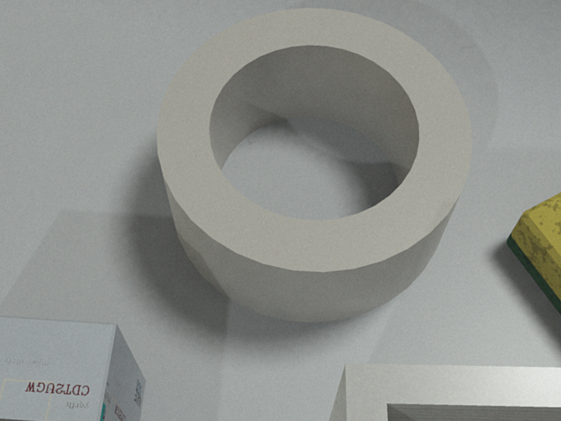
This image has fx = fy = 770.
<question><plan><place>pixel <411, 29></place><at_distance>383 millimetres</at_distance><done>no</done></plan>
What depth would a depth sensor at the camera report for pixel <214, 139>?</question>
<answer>It's roughly 297 millimetres from the lens.</answer>
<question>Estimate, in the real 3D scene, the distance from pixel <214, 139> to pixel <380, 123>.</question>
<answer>About 71 millimetres.</answer>
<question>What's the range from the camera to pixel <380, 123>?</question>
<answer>Pixel <380, 123> sits about 319 millimetres away.</answer>
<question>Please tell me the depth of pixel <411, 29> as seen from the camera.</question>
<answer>364 millimetres, roughly.</answer>
